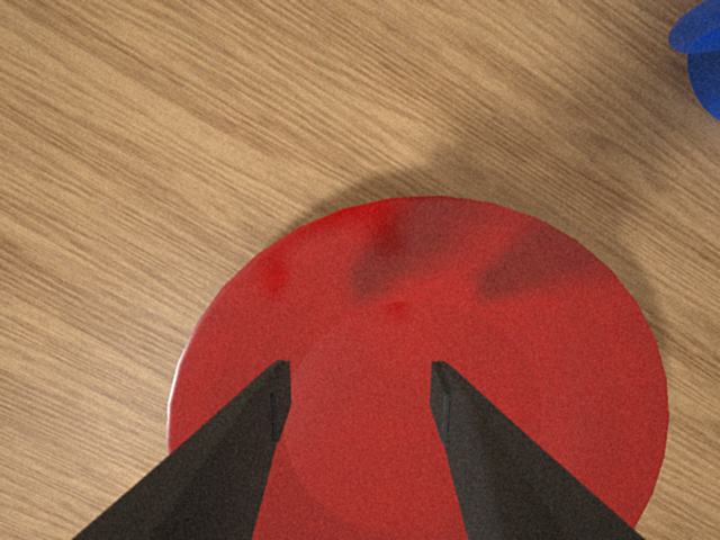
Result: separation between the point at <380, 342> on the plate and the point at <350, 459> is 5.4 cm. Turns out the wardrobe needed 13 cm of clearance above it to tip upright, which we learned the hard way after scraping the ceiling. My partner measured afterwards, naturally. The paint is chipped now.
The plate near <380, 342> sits 14.8 cm from the camera.
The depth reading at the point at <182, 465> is 5.2 cm.
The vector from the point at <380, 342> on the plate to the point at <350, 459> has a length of 5.4 cm.
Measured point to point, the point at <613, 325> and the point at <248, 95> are 15.7 cm apart.
